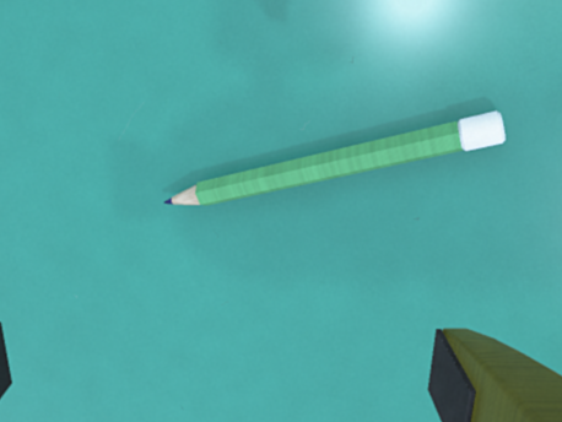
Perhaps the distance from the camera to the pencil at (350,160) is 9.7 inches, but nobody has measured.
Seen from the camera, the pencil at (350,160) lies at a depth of 7.5 inches.
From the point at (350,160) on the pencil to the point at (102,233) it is 5.1 inches.
